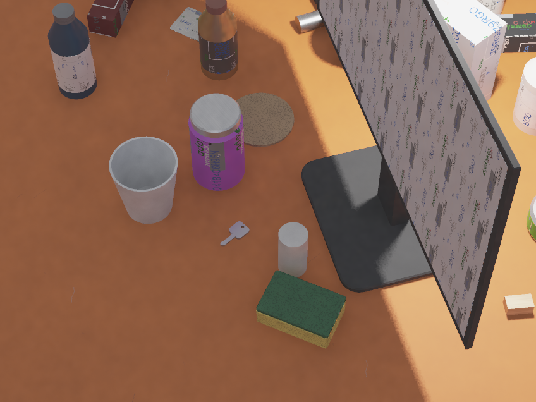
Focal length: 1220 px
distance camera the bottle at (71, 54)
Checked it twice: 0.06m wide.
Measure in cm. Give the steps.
True size = 6.0 cm, as given
Edges: (52, 54), (90, 47)
Size in the image = sqrt((90 - 52)^2 + (54 - 47)^2) = 39 px
Distance from the camera = focal length * true size / size in the image = 1220 * 6.0 / 39 = 187.7 cm
